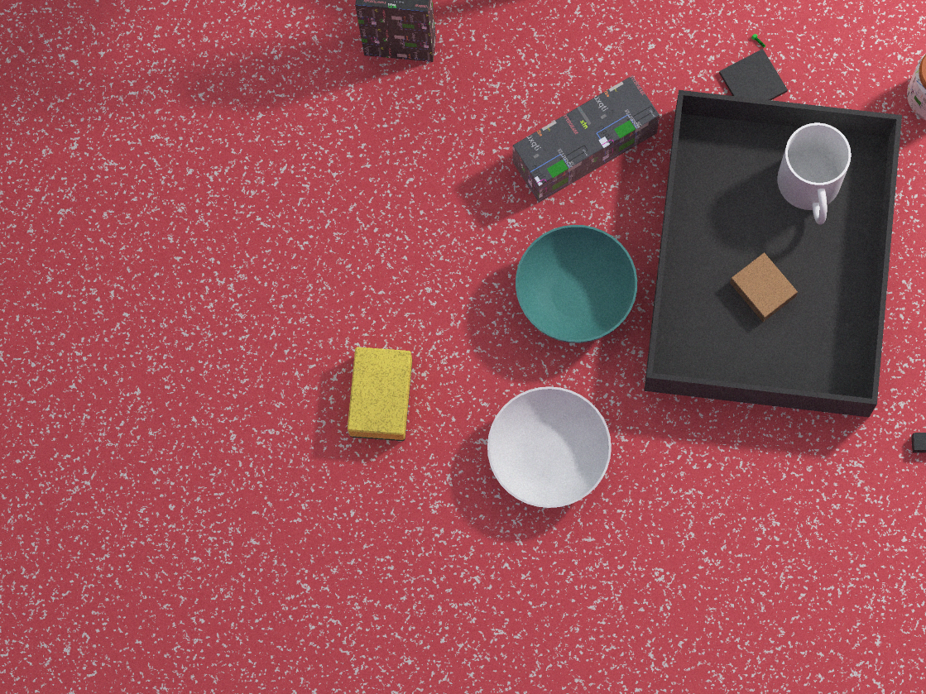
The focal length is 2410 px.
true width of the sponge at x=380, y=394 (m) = 0.07
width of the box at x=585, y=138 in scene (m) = 0.08
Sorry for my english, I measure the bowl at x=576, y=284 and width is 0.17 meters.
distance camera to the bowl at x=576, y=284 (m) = 3.43
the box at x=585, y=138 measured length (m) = 0.21
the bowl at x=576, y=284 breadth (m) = 0.17
